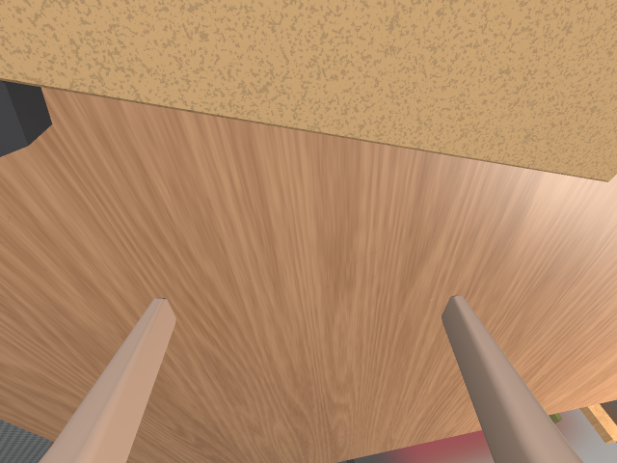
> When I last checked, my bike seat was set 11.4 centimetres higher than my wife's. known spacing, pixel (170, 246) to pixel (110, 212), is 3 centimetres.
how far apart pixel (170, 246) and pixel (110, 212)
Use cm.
3 centimeters
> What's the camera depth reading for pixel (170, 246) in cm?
Roughly 15.3 centimeters
